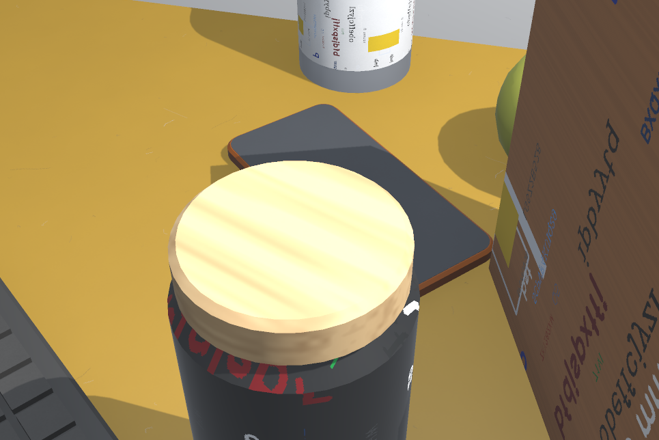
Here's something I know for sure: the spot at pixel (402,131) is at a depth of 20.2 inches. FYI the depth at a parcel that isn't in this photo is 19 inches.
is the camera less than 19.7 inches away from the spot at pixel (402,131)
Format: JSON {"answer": false}
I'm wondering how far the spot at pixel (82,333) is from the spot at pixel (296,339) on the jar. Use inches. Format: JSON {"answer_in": 9}
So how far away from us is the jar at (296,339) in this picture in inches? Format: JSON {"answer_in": 7.7}
